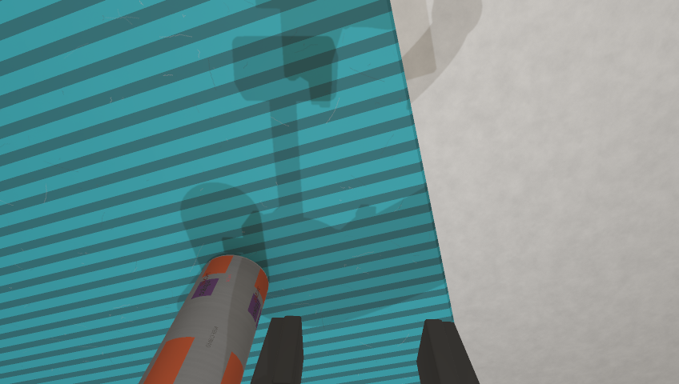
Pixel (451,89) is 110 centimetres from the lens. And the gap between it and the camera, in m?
1.1 m
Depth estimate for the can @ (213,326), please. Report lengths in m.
0.213 m
